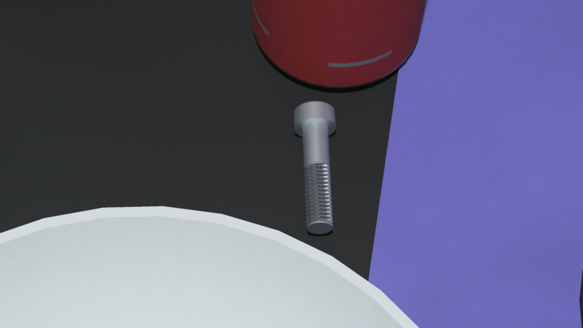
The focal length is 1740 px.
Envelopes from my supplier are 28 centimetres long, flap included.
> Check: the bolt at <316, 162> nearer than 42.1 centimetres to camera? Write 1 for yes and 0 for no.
0
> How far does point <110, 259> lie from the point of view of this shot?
46.7 centimetres
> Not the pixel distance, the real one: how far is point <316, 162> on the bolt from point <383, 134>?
2.8 centimetres
